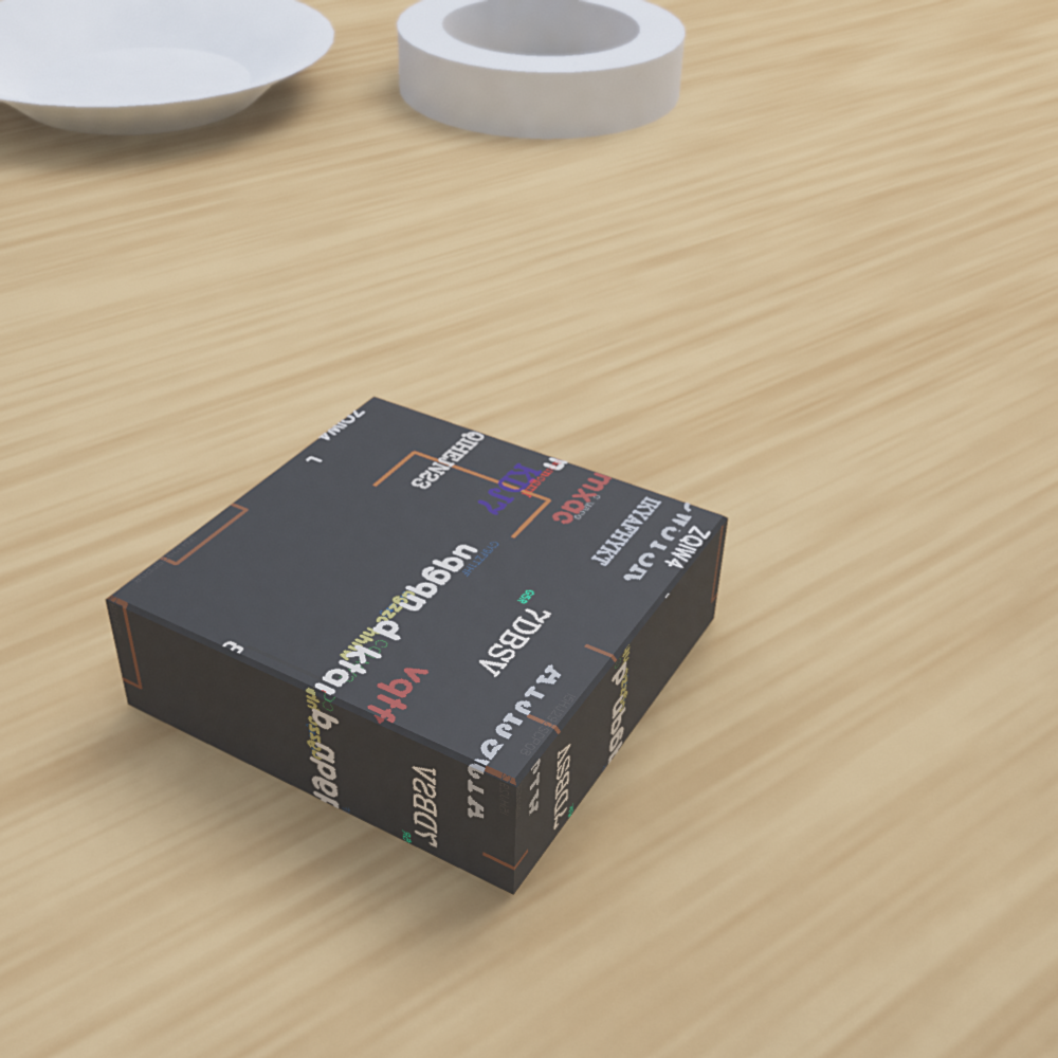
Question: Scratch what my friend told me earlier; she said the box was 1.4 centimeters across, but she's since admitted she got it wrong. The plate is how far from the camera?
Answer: About 52.8 centimeters

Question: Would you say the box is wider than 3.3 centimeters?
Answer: Yep

